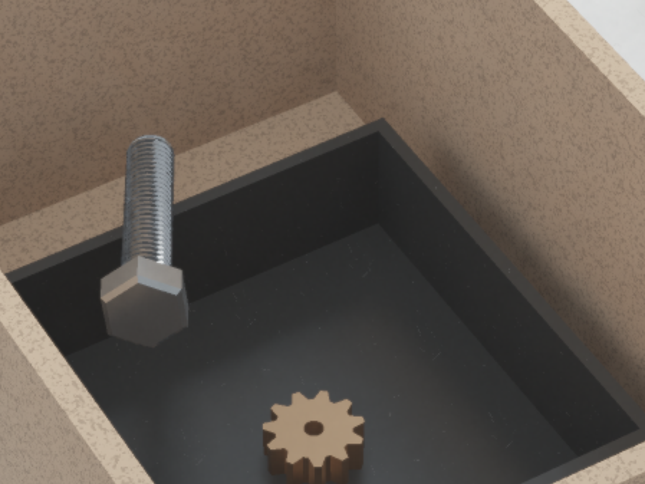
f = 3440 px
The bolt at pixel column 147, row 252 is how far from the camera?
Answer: 1.329 m.
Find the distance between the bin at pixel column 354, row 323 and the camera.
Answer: 1.412 m.
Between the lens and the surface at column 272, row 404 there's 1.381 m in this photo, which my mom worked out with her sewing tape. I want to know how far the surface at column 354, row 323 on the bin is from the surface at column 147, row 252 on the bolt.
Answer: 0.12 m.
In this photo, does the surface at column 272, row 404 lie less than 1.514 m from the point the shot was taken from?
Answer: Yes.
